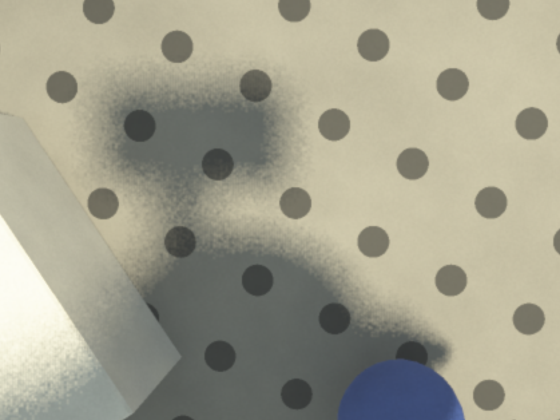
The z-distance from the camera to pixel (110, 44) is 20.9 centimetres.
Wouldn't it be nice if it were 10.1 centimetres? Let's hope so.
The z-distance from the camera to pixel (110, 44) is 20.9 centimetres.
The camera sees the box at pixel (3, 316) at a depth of 16.5 centimetres.
